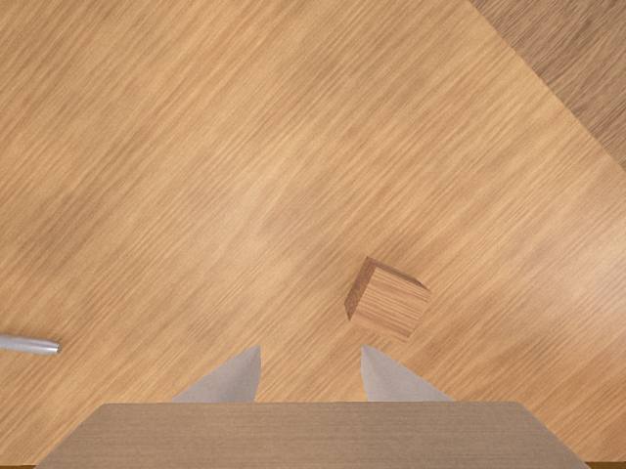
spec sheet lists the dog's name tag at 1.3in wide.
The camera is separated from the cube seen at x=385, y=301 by 8in.
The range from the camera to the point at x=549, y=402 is 9in.
